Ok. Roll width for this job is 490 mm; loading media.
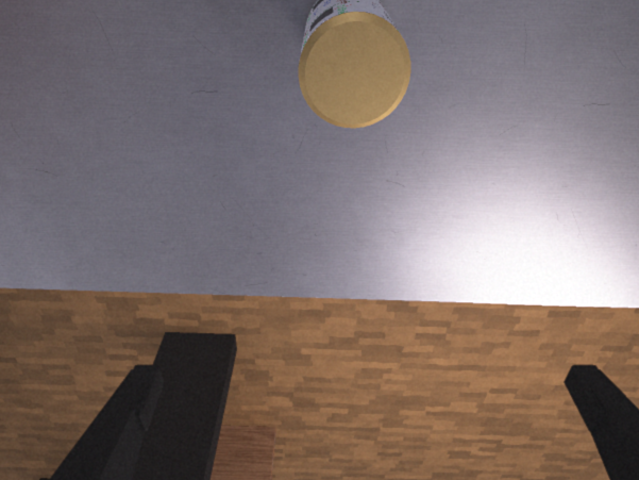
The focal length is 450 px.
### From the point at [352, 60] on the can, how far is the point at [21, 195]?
Around 378 mm.

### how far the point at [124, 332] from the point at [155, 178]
Around 1565 mm.

